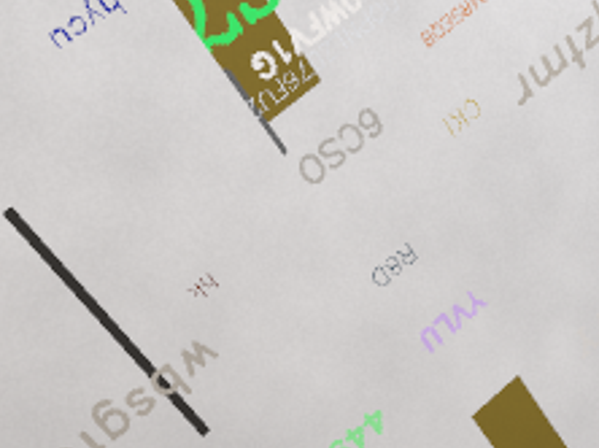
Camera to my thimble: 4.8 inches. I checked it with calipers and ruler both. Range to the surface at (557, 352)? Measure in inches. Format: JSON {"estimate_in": 6.9}
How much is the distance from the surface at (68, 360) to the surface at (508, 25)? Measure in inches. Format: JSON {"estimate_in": 4.3}
